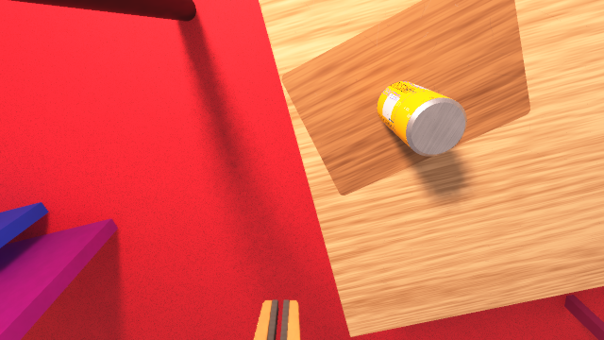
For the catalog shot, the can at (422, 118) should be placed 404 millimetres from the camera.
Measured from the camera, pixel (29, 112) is 1286 millimetres away.
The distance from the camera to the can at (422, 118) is 303 millimetres.
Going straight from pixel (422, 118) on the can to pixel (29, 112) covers 1674 millimetres.
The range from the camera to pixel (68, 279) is 1215 millimetres.
